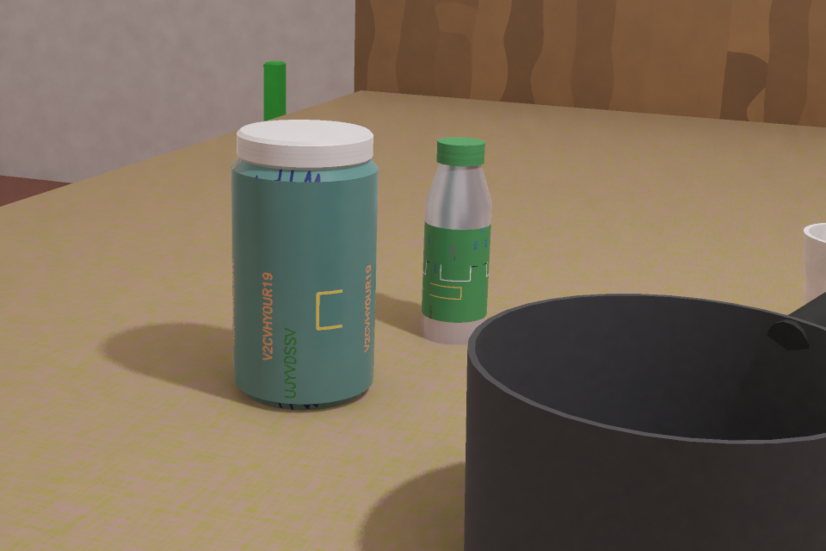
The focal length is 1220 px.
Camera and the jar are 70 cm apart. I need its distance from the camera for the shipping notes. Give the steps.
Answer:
Distance from the camera = 70.0 cm (given)
Answer: 70.0 cm
